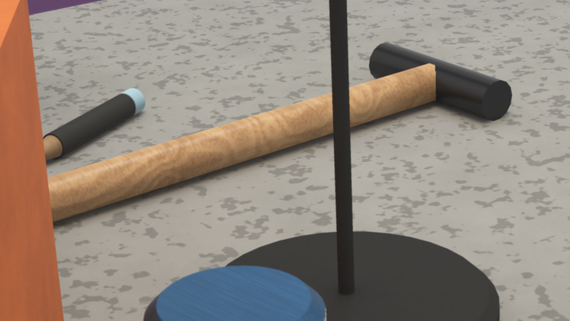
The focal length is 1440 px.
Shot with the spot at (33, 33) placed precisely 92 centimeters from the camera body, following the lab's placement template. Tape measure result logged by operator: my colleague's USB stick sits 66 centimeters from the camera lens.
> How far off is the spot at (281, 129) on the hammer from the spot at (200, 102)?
Roughly 9.7 centimeters.
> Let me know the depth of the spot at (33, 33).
92 centimeters.
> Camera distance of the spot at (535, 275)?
Roughly 57.8 centimeters.
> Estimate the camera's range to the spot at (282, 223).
Roughly 63.5 centimeters.
